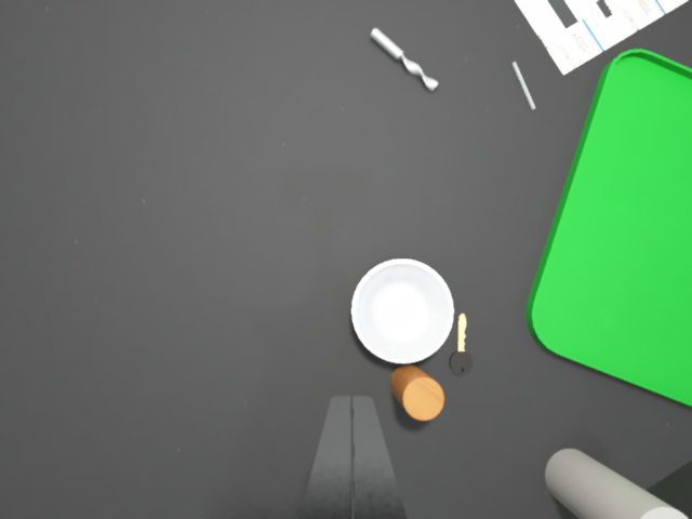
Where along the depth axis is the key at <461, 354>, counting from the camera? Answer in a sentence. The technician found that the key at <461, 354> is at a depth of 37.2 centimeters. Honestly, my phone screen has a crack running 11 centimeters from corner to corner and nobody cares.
Measured from the camera, the key at <461, 354> is 37.2 centimeters away.

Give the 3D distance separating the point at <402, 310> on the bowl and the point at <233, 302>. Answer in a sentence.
A string stretched from the point at <402, 310> on the bowl to the point at <233, 302> would measure 16.8 centimeters.

